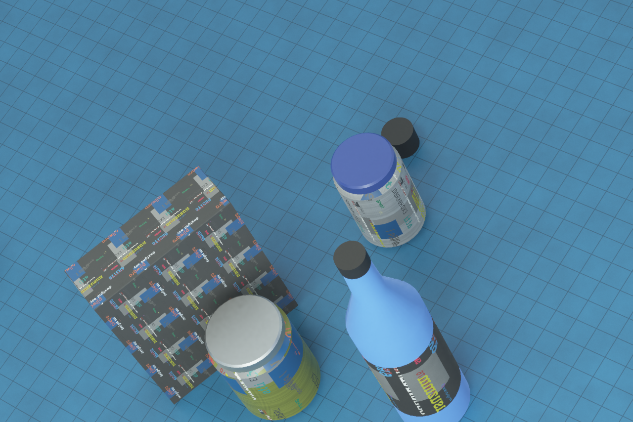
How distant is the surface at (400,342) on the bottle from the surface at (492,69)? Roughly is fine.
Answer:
0.5m
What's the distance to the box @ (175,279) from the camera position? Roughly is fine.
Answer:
2m
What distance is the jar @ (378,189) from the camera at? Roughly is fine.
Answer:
2m
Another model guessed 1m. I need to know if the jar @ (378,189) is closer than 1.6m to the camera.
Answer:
no
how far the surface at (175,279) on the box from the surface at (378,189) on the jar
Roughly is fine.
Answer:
0.2m
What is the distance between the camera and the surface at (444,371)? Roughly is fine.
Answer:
1.9m
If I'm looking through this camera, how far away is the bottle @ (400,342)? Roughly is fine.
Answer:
1.8m
